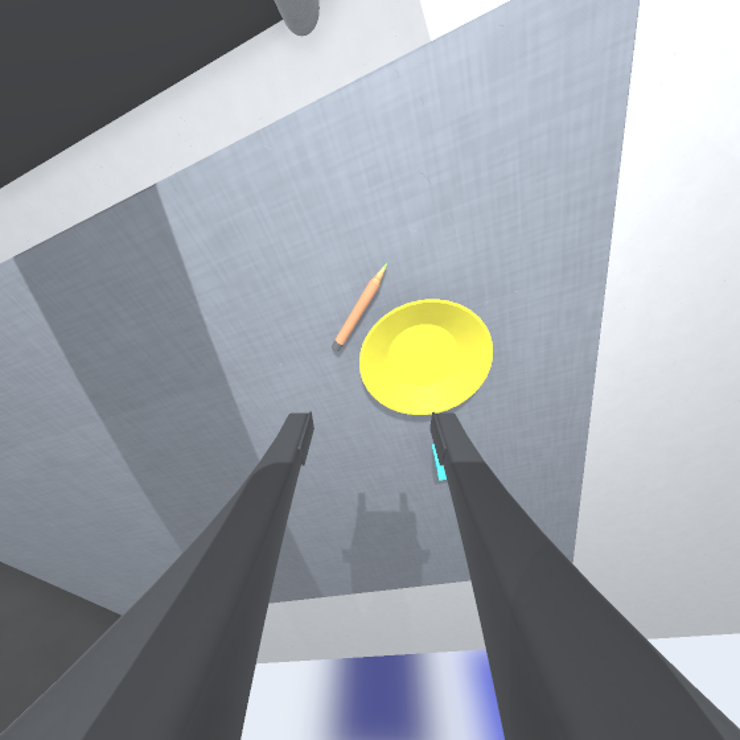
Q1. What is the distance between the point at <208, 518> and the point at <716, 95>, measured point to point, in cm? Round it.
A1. Approximately 152 centimetres

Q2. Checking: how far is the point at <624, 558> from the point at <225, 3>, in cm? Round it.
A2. Approximately 324 centimetres

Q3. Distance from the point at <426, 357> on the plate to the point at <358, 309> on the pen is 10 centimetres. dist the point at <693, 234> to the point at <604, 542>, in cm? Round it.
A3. Approximately 203 centimetres

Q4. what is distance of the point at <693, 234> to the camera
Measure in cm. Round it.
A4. Approximately 83 centimetres

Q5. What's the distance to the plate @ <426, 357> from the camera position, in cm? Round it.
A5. Approximately 31 centimetres

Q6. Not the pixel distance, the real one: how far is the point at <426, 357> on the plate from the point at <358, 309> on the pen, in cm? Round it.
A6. 10 centimetres

